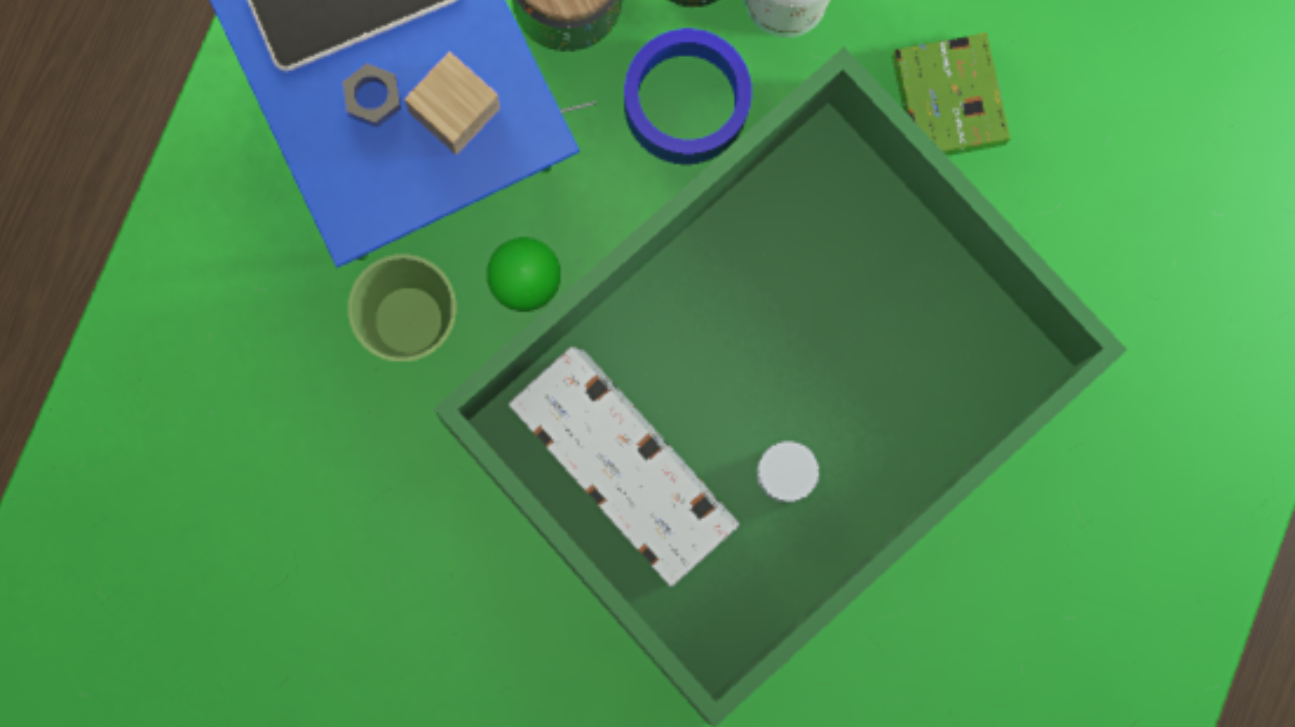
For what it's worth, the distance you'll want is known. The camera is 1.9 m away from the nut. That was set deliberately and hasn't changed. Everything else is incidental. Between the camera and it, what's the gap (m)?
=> 1.9 m
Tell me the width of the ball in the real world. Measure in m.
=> 0.05 m
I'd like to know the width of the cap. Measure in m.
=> 0.04 m
